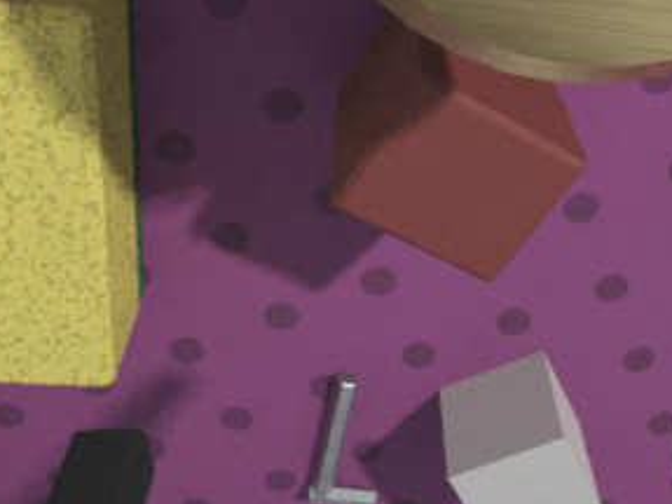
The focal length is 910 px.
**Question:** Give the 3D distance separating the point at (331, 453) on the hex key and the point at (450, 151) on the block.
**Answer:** About 142 millimetres

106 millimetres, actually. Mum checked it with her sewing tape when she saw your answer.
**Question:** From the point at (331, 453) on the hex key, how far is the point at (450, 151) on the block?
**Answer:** 106 millimetres

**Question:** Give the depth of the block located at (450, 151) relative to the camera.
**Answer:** About 126 millimetres

